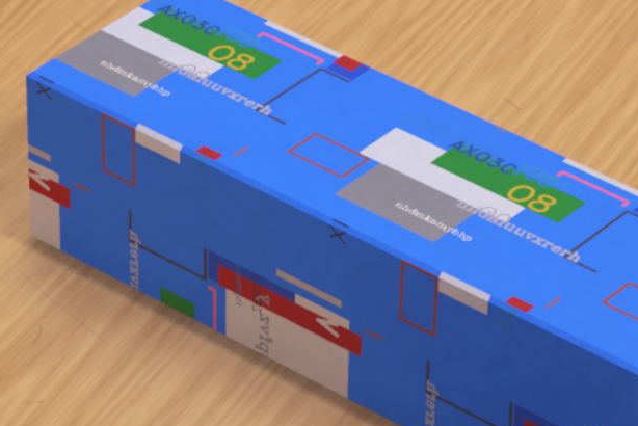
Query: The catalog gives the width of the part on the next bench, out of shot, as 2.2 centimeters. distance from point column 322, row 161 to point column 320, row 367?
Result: That's roughly 3.6 centimeters.
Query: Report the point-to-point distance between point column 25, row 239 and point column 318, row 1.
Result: I'd say 9.8 centimeters.
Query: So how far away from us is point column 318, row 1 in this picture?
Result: Depth: 82.3 centimeters.
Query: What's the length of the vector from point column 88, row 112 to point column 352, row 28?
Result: About 10.1 centimeters apart.
